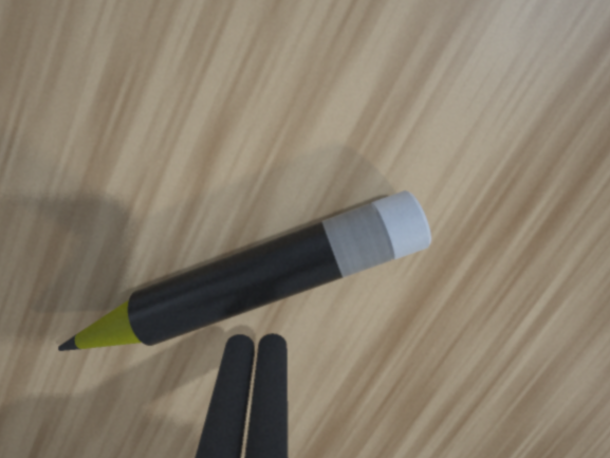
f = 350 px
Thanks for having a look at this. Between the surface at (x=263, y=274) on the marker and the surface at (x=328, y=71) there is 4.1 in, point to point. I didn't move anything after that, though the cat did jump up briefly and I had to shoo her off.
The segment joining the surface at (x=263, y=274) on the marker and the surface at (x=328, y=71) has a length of 4.1 in.
